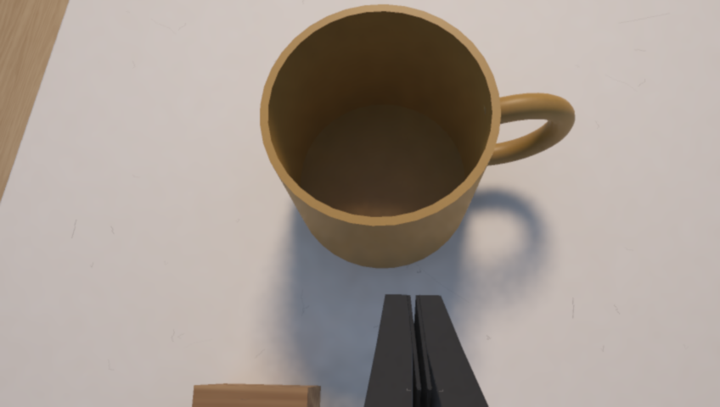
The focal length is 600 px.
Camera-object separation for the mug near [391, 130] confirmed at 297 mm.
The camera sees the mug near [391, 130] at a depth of 297 mm.
